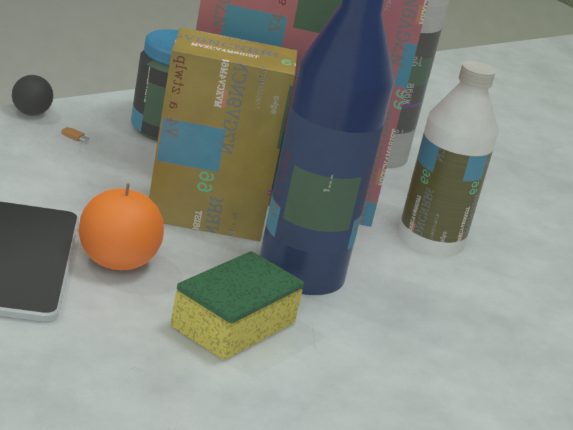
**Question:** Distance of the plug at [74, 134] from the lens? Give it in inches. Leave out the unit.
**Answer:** 46.3

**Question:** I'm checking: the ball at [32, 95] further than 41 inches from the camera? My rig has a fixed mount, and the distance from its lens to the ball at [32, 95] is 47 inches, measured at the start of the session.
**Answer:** Yes.

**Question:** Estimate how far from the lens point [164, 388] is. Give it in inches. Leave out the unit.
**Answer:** 34.3

